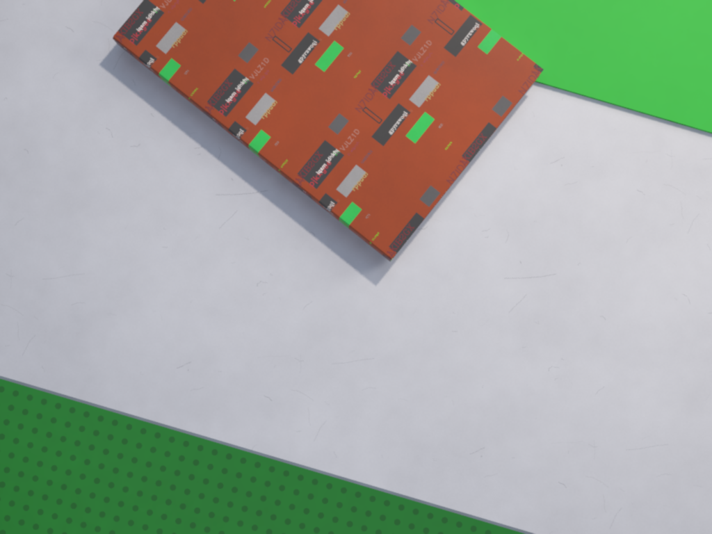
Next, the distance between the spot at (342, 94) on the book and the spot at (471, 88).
Approx. 0.078 meters

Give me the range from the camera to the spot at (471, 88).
Approx. 0.532 meters

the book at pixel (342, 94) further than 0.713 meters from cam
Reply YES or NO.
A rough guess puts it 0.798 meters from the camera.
NO

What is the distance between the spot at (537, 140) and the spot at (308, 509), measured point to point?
Approx. 0.724 meters

